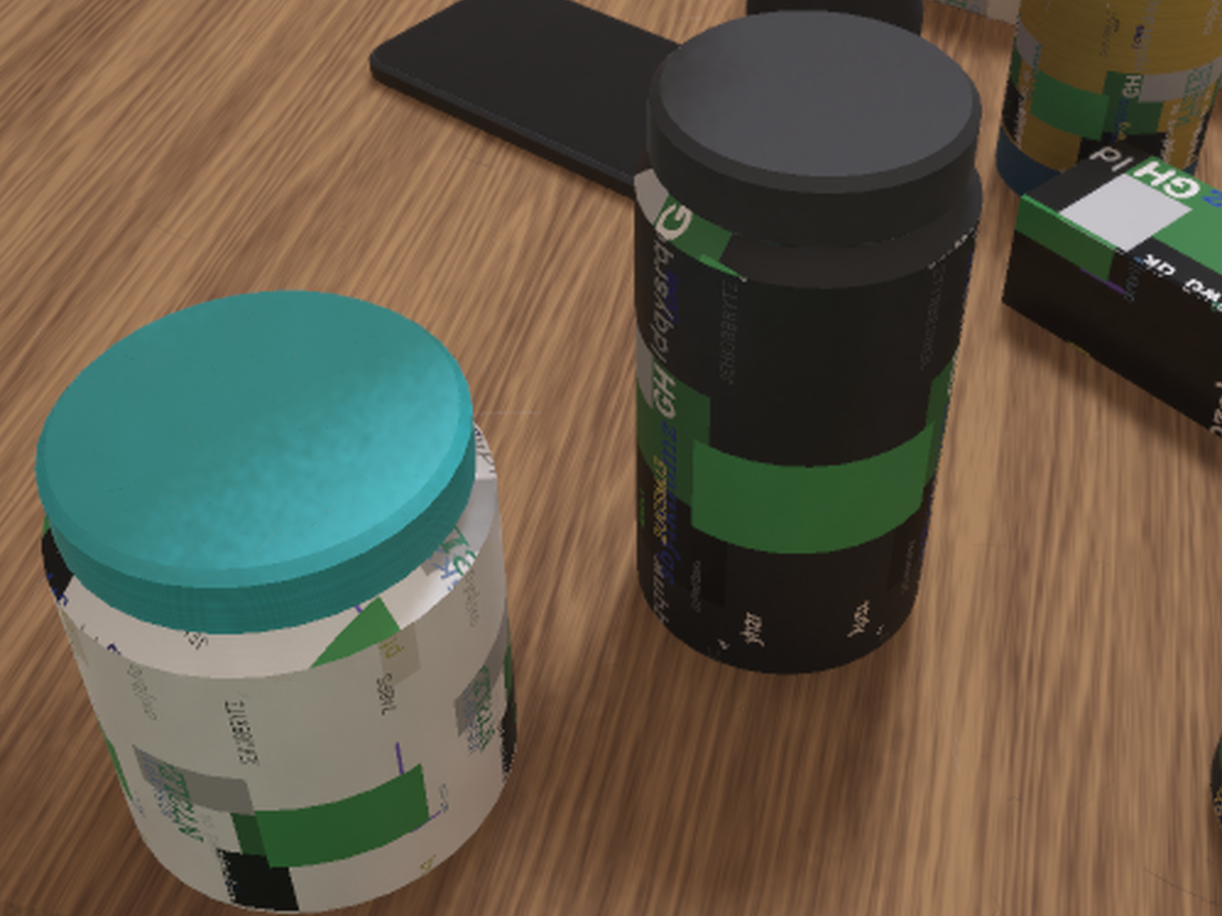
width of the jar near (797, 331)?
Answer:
approximately 6.1 cm
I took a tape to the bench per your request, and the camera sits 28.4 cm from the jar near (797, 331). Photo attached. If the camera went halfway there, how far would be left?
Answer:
14.2 cm
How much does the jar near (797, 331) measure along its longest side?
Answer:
approximately 13.8 cm
